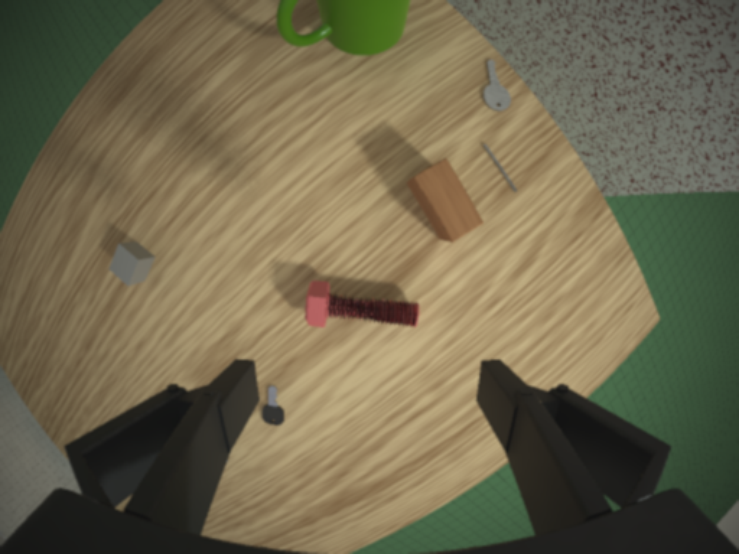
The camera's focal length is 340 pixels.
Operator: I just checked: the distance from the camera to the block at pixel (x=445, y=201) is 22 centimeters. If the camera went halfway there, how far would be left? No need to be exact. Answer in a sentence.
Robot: That would be 11 centimeters.
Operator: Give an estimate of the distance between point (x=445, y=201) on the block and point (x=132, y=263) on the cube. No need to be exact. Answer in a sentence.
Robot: The segment joining point (x=445, y=201) on the block and point (x=132, y=263) on the cube has a length of 25 centimeters.
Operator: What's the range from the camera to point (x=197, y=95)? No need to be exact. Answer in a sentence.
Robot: The camera is separated from point (x=197, y=95) by 24 centimeters.
